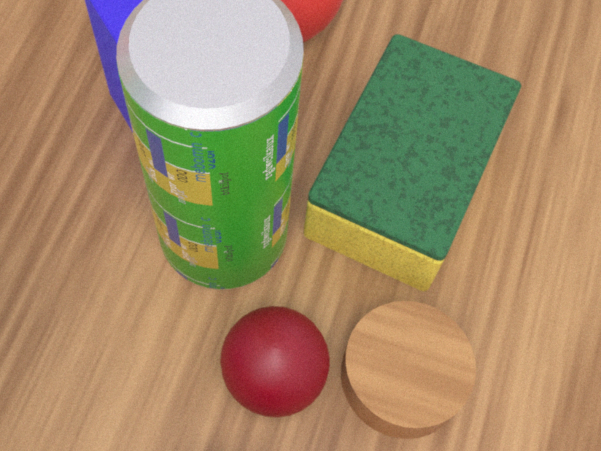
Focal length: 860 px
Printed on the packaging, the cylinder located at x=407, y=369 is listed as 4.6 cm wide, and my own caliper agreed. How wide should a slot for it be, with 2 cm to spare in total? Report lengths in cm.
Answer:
6.6 cm
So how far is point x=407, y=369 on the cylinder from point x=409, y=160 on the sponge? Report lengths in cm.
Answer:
7.7 cm
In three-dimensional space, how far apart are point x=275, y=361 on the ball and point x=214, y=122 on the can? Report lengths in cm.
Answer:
10.1 cm
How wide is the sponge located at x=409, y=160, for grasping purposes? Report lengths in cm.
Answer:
5.4 cm
